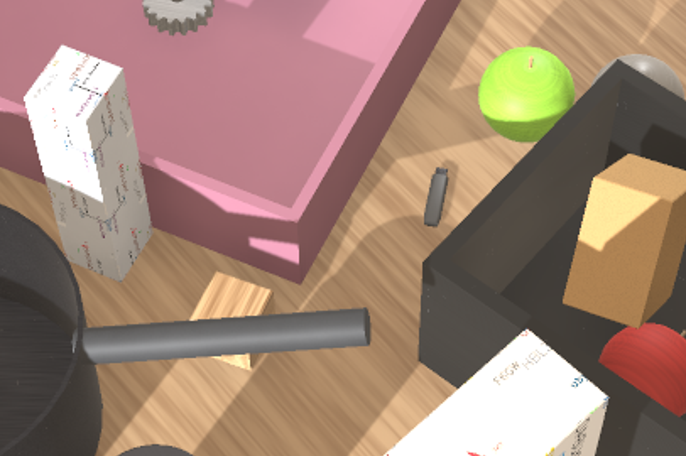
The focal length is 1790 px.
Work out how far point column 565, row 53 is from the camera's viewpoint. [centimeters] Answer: roughly 130.1 cm
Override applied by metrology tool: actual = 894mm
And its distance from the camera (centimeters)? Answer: 89.4 cm
